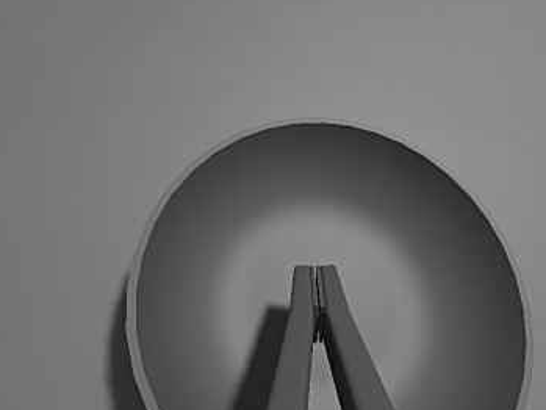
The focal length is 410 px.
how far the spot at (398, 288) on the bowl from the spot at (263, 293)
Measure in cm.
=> 6.2 cm
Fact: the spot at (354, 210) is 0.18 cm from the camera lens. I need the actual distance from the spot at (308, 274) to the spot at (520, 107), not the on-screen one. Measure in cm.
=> 19.7 cm
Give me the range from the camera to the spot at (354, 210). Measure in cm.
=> Roughly 19.8 cm. The 0.18 cm figure must have the wrong number or unit.
